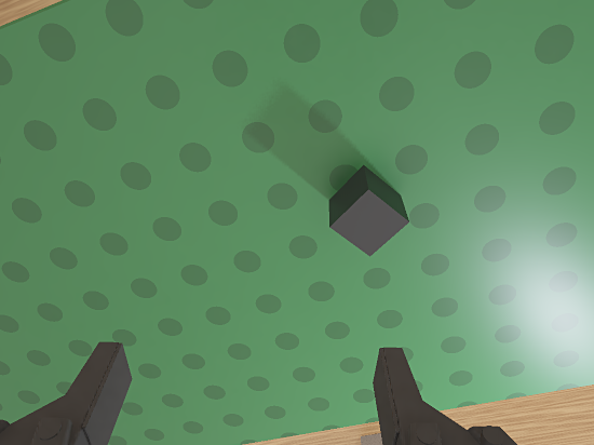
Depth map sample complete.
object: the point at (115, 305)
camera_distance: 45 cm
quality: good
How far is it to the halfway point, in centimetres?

22.5 cm

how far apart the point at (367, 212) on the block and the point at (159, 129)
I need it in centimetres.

About 17.6 cm

